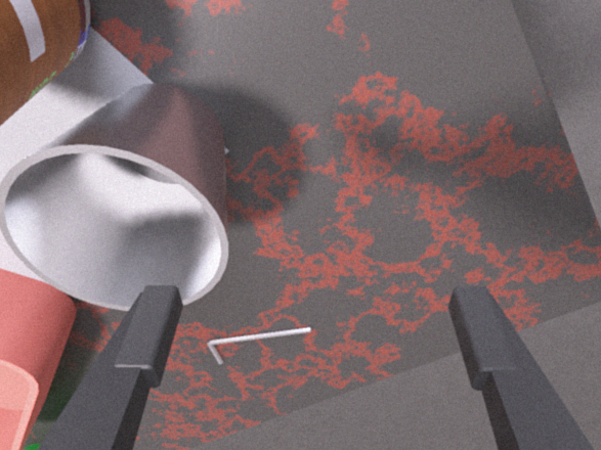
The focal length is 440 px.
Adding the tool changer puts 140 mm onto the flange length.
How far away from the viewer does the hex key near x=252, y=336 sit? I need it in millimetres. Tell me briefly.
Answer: 336 mm from the camera.
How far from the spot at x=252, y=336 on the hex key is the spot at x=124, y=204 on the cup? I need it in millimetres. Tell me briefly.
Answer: roughly 156 mm
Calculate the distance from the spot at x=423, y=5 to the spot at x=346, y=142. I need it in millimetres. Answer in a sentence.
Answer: It comes to 72 mm.
